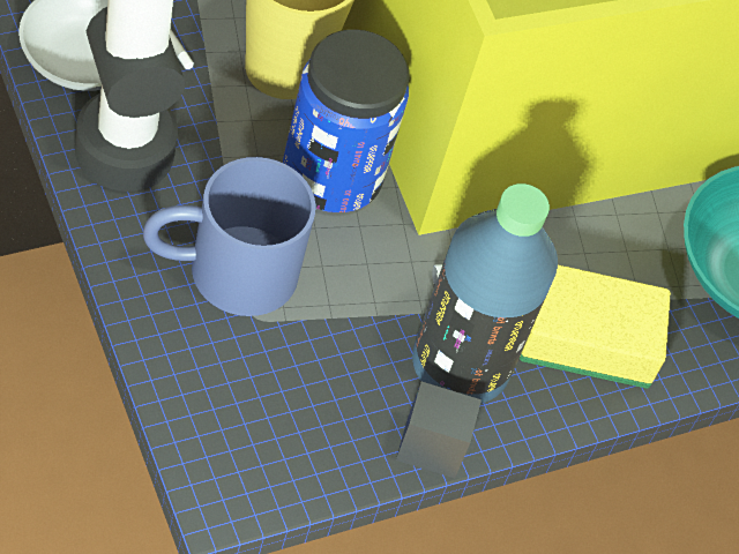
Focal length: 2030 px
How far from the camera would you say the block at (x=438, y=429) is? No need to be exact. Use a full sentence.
Seen from the camera, the block at (x=438, y=429) lies at a depth of 1.3 metres.

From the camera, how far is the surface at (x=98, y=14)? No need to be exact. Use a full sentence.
Relative to the camera, the surface at (x=98, y=14) sits at a depth of 1.3 metres.

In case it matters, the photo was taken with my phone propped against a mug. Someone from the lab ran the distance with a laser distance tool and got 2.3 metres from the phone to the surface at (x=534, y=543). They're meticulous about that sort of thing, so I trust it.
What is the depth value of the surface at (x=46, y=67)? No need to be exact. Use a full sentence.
The z-distance from the camera to the surface at (x=46, y=67) is 1.4 metres.

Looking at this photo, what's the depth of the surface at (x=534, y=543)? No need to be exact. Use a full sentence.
Seen from the camera, the surface at (x=534, y=543) lies at a depth of 2.3 metres.

